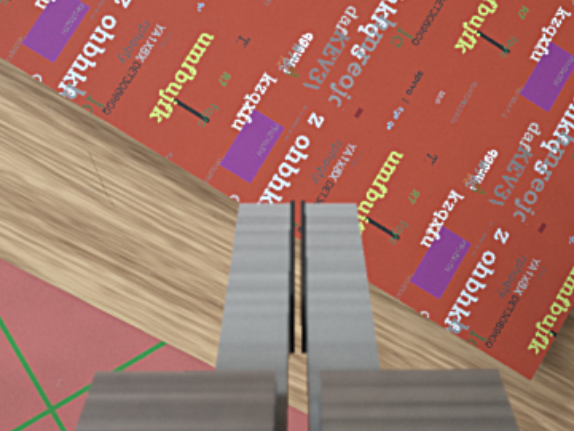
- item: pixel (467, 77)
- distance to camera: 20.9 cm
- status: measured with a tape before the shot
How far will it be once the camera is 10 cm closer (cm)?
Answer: 10.9 cm
